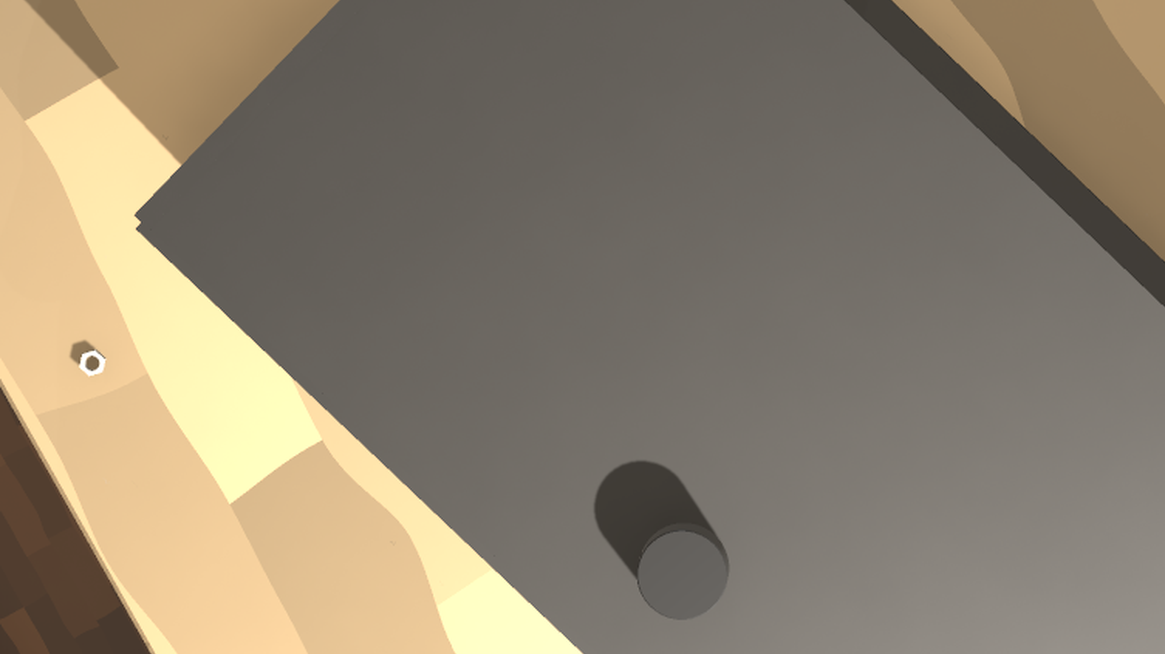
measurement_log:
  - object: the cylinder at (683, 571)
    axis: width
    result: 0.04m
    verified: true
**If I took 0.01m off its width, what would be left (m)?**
It works out to 0.03m.

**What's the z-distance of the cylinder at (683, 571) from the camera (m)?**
3.69m.

